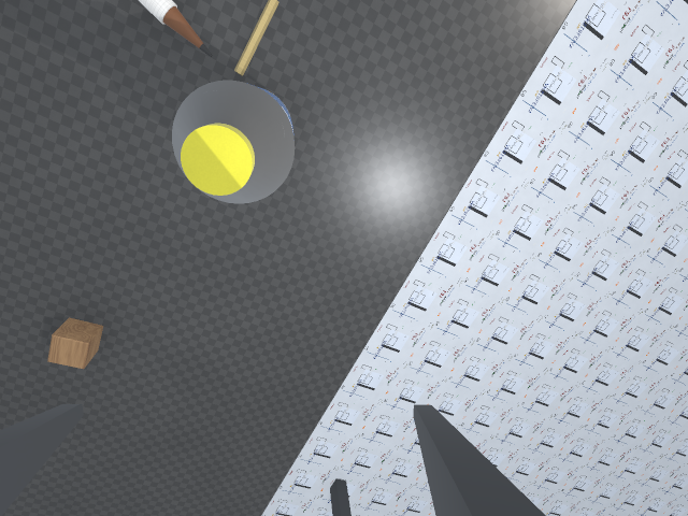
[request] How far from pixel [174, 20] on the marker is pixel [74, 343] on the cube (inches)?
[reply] 12 inches
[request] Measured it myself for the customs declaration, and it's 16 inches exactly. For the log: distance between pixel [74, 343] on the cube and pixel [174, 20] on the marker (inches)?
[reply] 16 inches
